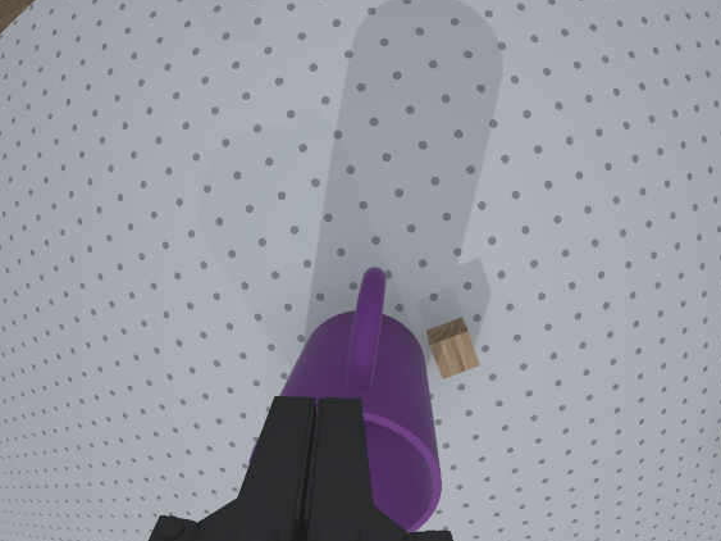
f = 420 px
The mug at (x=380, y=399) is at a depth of 14 centimetres.
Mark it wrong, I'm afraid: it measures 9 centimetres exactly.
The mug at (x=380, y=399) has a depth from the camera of 9 centimetres.
